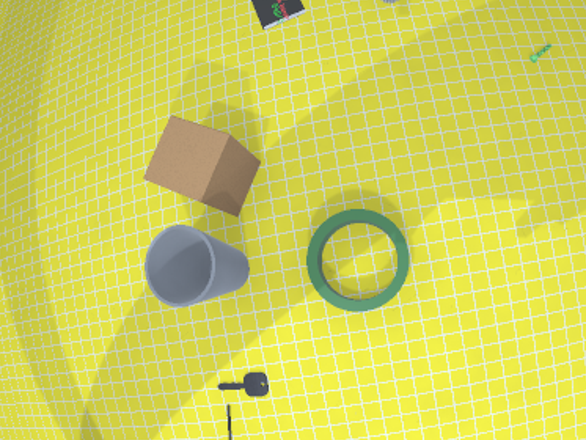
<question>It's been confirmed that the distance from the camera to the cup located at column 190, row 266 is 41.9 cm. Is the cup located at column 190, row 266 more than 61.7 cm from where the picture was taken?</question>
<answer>No.</answer>
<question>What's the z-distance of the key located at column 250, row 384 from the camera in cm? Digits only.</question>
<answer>42.9</answer>
